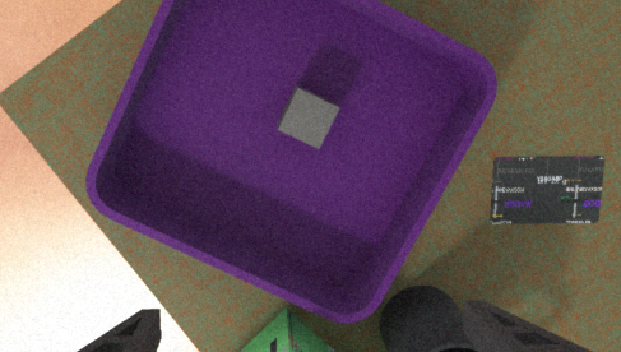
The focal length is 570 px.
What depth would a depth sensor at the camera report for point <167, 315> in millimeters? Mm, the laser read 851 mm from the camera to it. 851 mm
